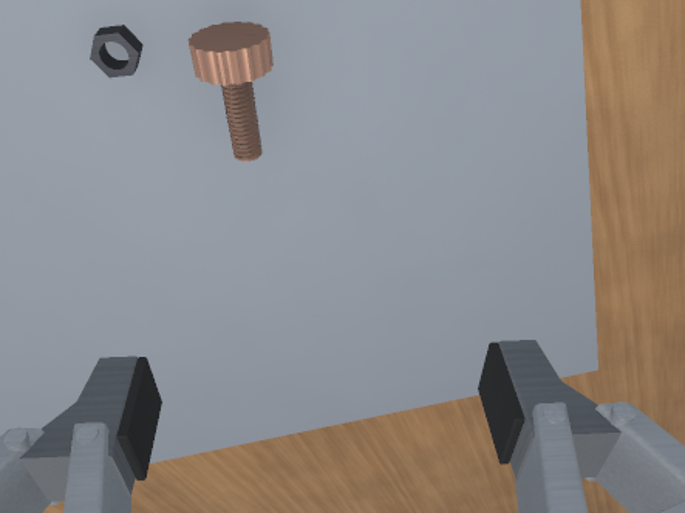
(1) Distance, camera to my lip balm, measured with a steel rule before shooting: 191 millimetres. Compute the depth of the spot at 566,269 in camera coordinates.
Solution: 303 millimetres
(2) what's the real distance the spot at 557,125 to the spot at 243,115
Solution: 133 millimetres
